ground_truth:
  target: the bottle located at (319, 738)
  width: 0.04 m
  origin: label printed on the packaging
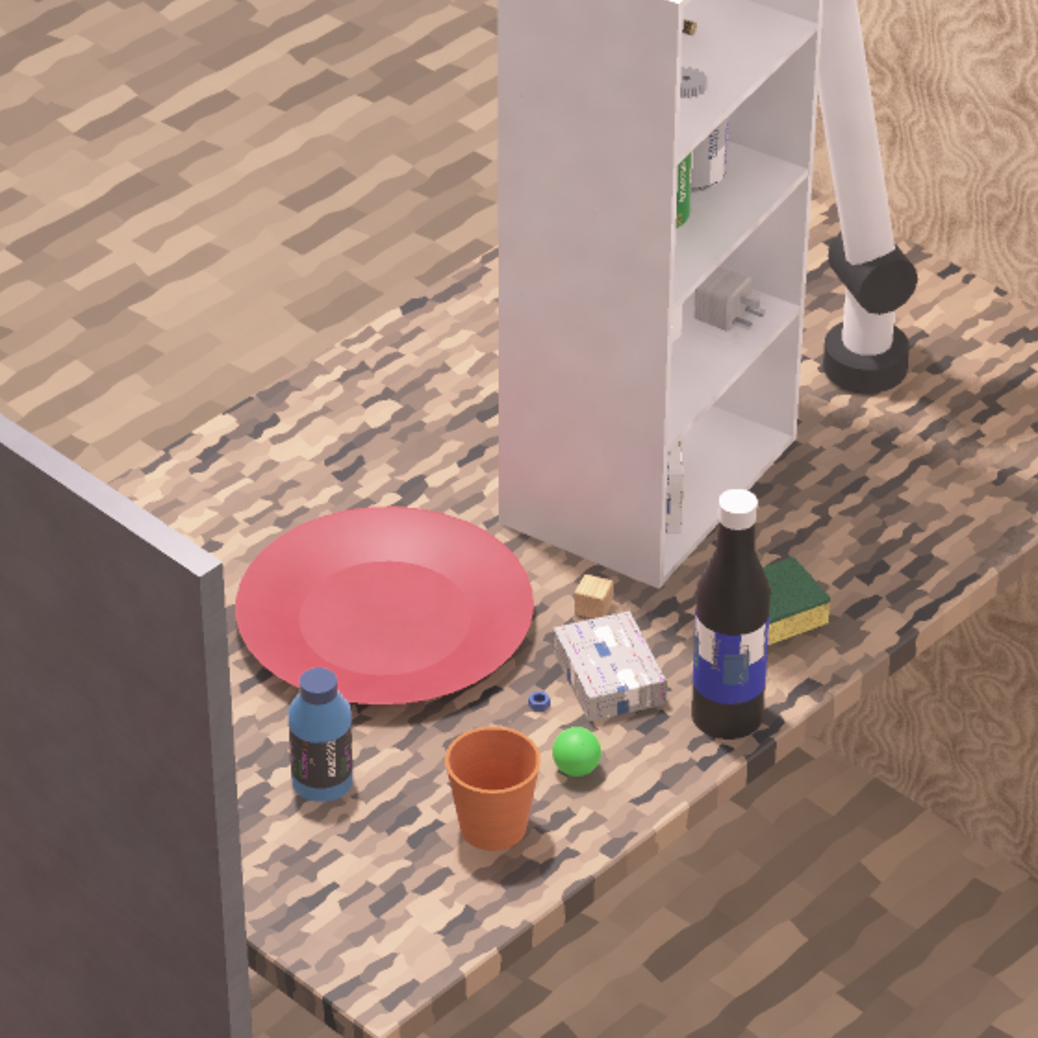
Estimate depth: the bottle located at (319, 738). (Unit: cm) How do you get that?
Real size = 4.0 cm (your figure)
Edges: (289, 736), (350, 733)
Size in pixels = √((350 − 289)² + (736 − 733)²) = 61 px
Focal length ≈ 3830 px
Distance = focal length × real size / size in pixels = 3830 × 4.0 / 61 = 251.1 cm
